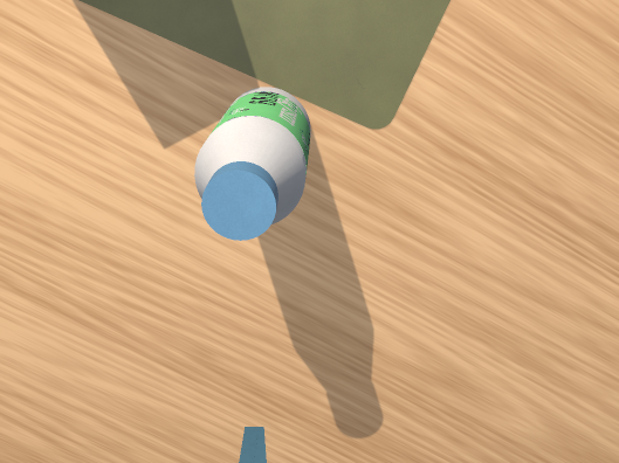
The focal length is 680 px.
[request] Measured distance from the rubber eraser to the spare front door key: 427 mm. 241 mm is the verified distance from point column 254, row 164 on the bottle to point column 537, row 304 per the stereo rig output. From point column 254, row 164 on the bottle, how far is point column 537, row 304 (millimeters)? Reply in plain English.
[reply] The stated value is 241 millimetres.
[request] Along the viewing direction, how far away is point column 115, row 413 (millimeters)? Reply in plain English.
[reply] It's 474 millimetres away.
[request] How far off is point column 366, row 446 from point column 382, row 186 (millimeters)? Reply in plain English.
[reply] 191 millimetres
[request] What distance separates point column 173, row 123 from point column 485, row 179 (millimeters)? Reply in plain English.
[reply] 187 millimetres
